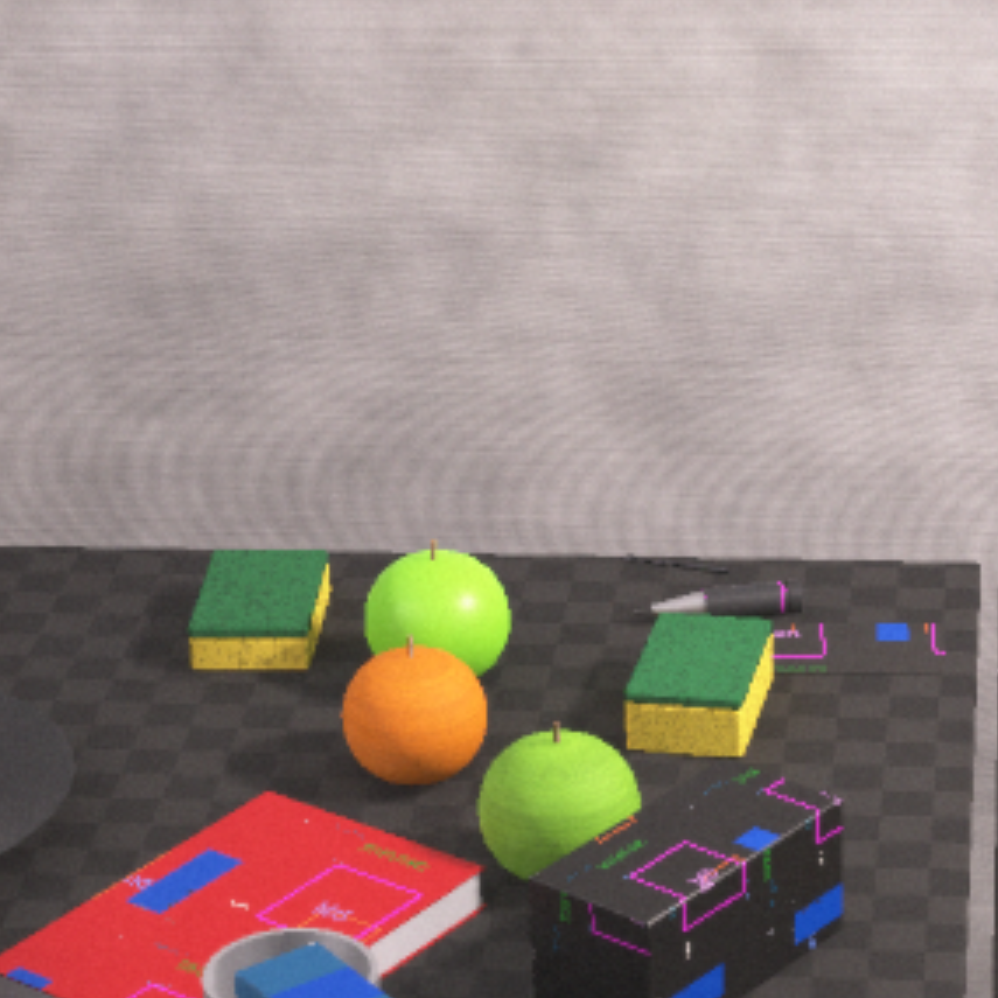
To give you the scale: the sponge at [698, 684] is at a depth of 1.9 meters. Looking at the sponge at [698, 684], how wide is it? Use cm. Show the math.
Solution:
Distance ≈ 190.0 cm (as stated)
Opposite edges: (632, 680), (765, 690)
Apparent span = √((765 − 632)² + (690 − 680)²) = 133 px
Focal length ≈ 4030 px
True span = distance × apparent span / focal length = 190.0 × 133 / 4030 = 6.3 cm
